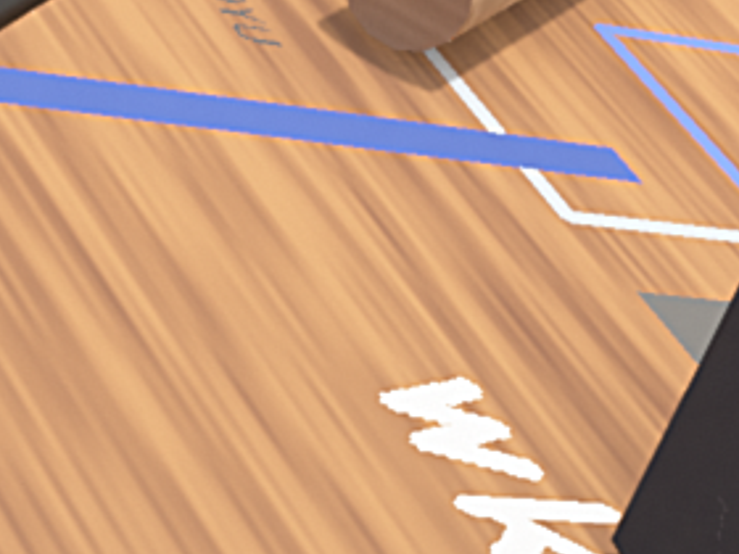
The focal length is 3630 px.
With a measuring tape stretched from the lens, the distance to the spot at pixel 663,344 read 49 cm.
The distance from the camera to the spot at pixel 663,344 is 49 cm.
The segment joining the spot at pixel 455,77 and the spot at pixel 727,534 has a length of 14 cm.
